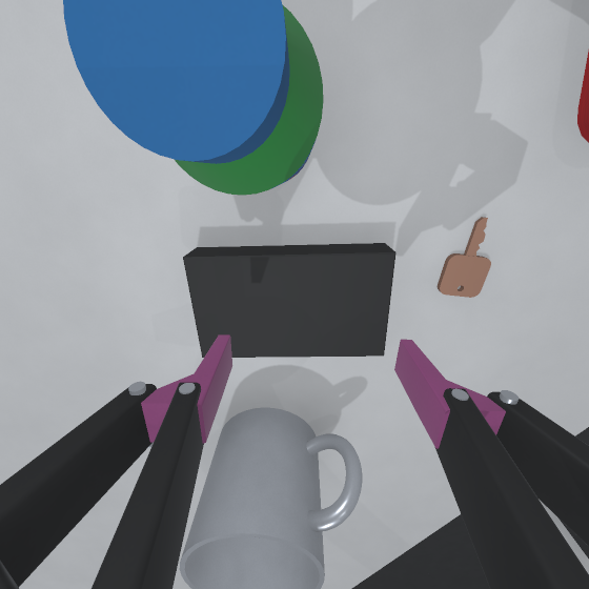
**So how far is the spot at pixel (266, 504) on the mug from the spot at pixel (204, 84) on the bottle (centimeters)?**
19 cm

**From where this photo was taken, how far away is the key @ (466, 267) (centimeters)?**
17 cm

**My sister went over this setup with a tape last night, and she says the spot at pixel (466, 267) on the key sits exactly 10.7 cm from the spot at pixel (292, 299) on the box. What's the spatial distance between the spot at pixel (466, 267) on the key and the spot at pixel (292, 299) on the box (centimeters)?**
10.7 cm

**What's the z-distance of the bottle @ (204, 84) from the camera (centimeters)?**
4 cm

